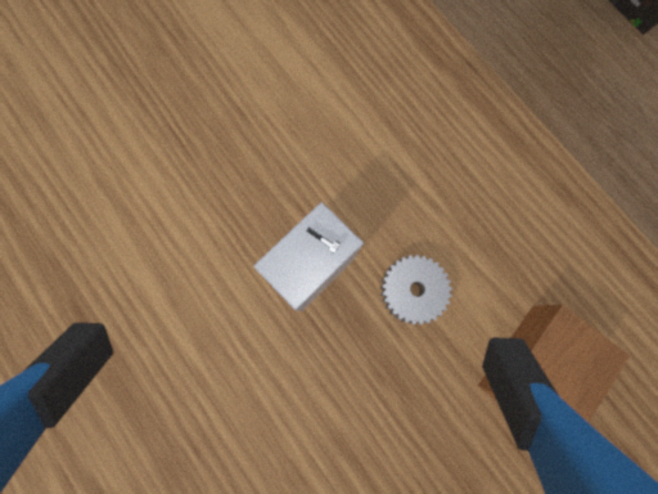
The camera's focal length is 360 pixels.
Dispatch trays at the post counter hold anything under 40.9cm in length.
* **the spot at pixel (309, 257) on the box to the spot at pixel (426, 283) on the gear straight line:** 10.7cm.
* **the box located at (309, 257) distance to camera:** 23.4cm.
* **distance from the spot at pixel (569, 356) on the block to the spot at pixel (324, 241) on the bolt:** 19.6cm.
